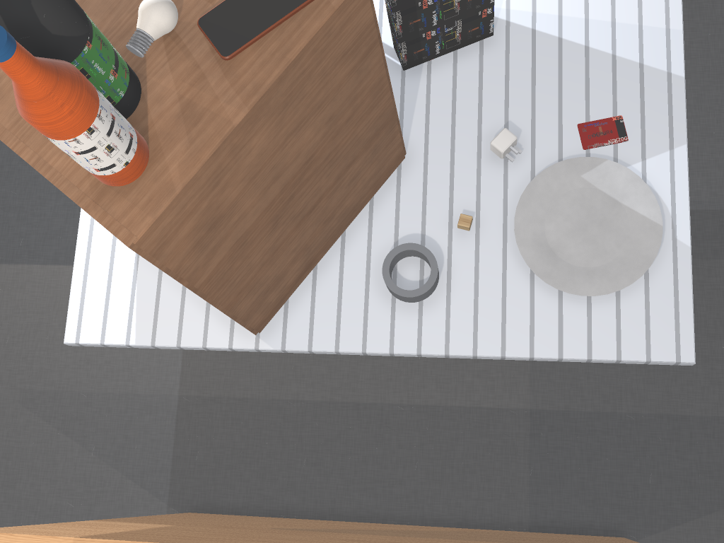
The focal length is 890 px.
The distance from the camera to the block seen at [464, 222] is 166 cm.
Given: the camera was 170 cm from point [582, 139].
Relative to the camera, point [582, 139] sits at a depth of 170 cm.
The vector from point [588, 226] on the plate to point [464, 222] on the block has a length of 23 cm.
